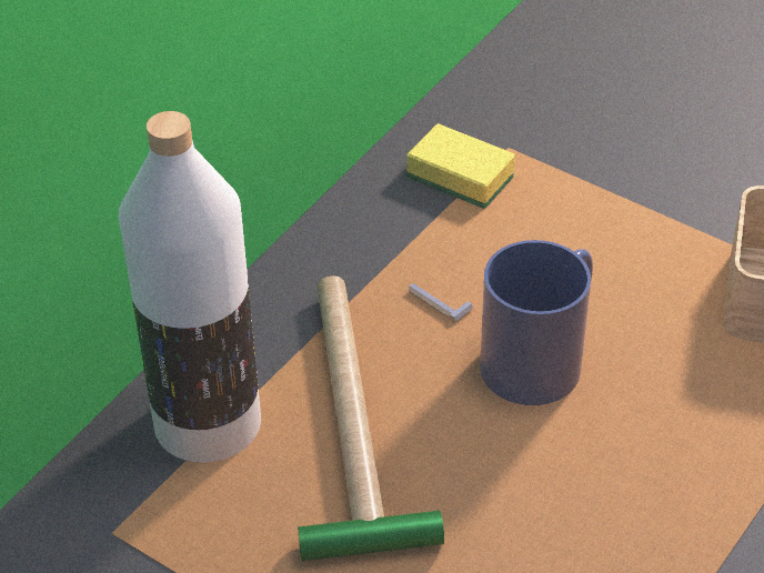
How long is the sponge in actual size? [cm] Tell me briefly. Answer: I make the sponge about 9.4 cm.
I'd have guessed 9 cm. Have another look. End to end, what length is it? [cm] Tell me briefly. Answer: Roughly 9.4 cm at its longest.
